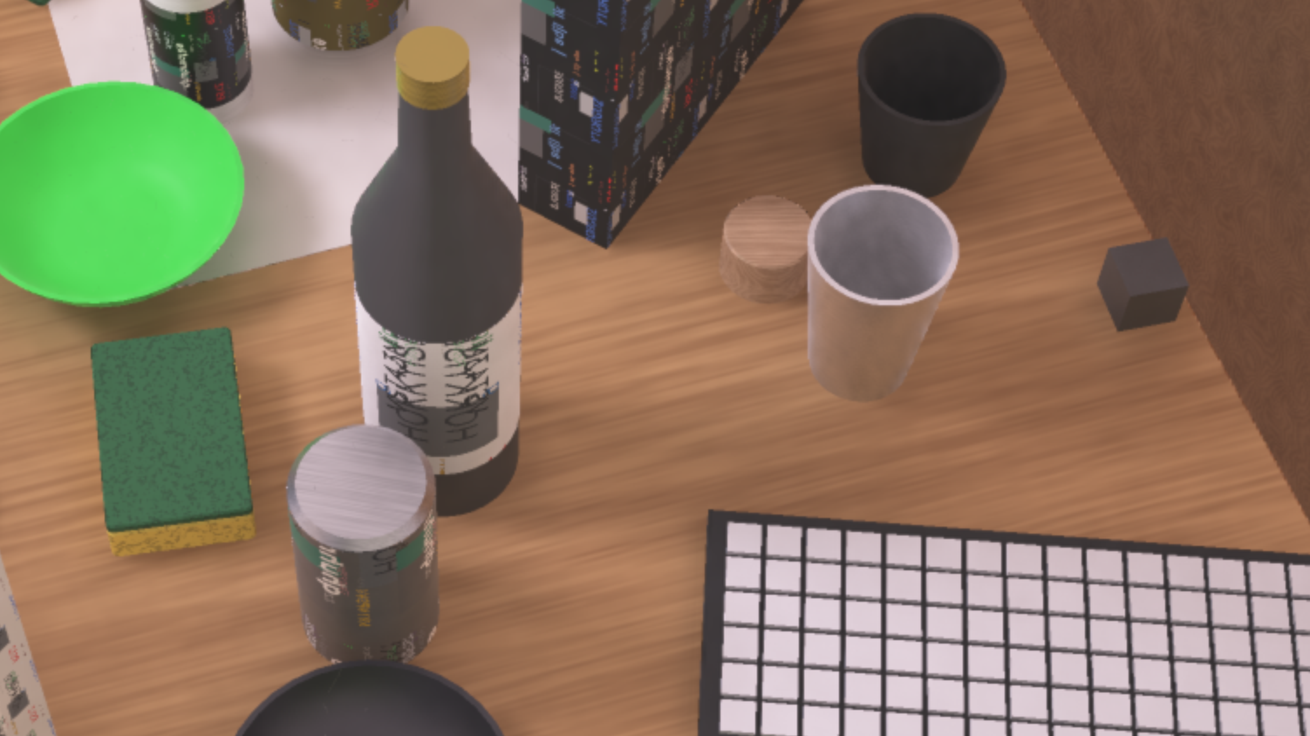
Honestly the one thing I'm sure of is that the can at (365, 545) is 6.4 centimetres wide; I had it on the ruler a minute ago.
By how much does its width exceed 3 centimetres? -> 3.4 centimetres
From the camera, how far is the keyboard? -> 121.8 centimetres
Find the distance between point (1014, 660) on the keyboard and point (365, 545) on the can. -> 31.8 centimetres
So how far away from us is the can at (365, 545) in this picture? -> 113.8 centimetres
